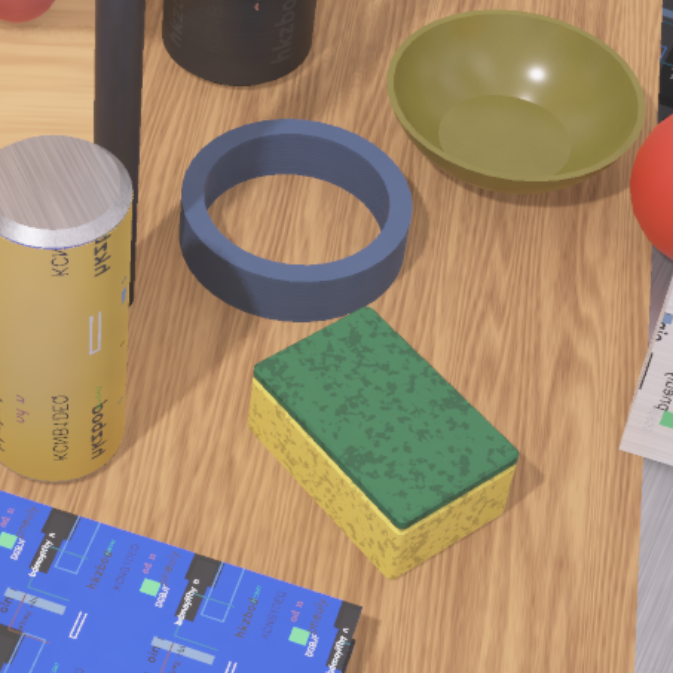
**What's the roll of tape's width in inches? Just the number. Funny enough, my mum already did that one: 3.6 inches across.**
3.6

